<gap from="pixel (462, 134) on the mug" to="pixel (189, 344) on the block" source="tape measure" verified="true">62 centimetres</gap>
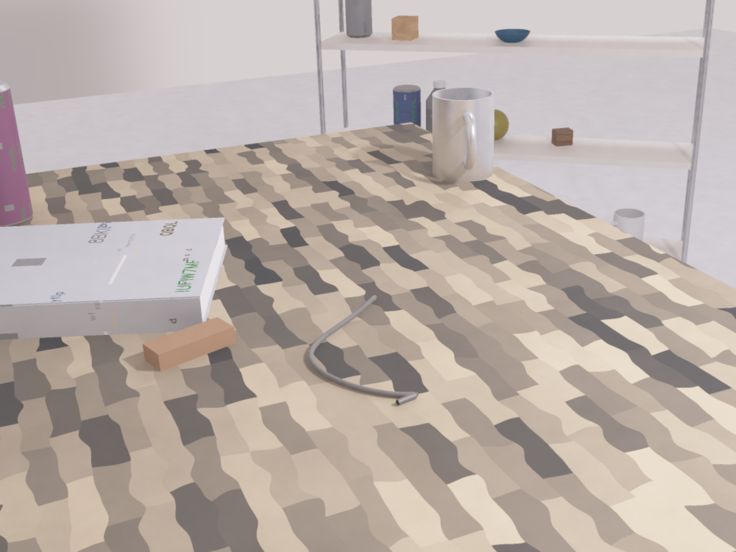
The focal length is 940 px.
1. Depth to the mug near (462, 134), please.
136.1 centimetres
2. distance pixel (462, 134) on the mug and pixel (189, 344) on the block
62 centimetres
